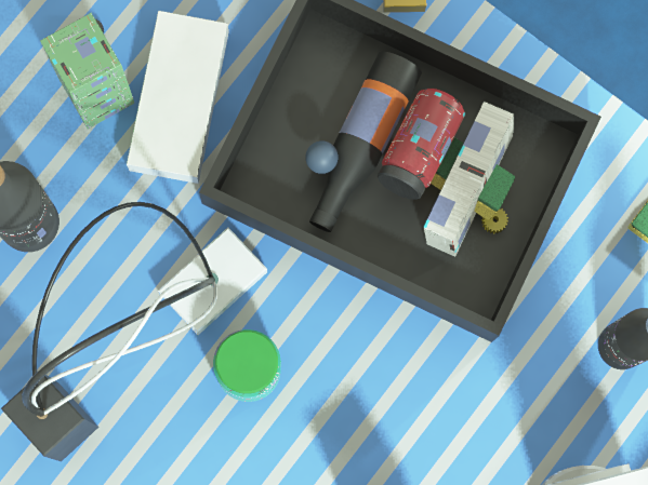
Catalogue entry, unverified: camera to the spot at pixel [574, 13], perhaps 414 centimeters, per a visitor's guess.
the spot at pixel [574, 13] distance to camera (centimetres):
301
